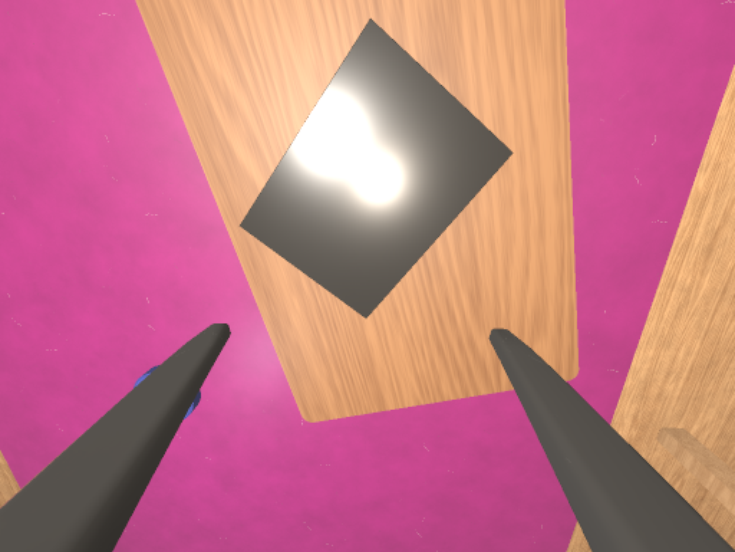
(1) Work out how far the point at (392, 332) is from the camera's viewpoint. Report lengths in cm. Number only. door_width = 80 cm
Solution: 40.2
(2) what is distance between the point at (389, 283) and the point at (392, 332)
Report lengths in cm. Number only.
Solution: 8.7
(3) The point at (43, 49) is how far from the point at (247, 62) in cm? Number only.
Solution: 22.2
